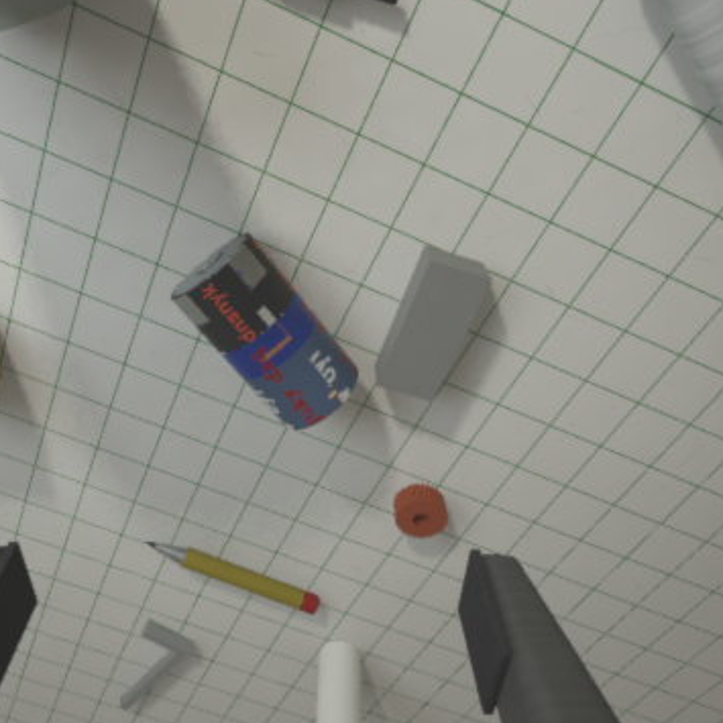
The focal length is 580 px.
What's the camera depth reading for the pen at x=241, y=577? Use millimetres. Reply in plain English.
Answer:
269 millimetres.
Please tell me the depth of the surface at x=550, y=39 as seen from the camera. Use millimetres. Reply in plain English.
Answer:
It's roughly 165 millimetres from the lens.
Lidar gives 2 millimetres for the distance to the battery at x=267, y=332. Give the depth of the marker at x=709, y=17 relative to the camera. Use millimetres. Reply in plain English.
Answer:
I'd estimate 151 millimetres.
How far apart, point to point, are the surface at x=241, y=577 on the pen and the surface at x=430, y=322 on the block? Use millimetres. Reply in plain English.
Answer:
156 millimetres or so.
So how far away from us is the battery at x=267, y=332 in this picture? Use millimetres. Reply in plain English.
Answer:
Roughly 176 millimetres. The 2 millimetres figure must have the wrong number or unit.
